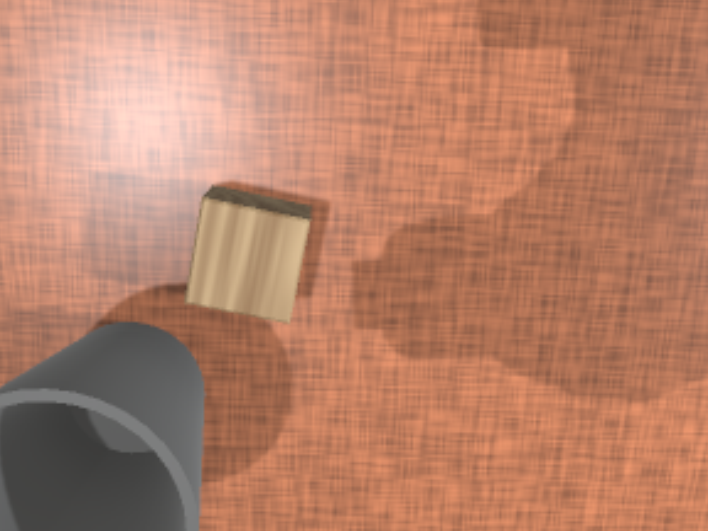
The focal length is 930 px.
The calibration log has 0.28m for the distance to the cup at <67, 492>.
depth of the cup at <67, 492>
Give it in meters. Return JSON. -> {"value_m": 0.28}
